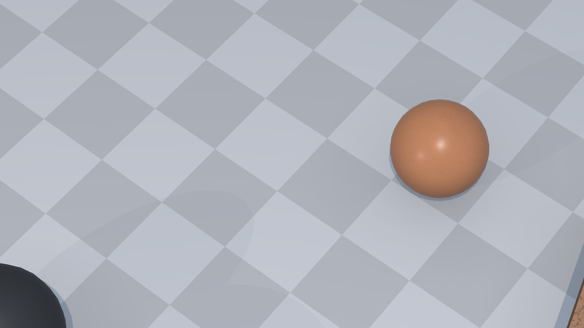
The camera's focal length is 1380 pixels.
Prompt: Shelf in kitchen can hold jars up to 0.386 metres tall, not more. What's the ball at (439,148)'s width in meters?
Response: 0.042

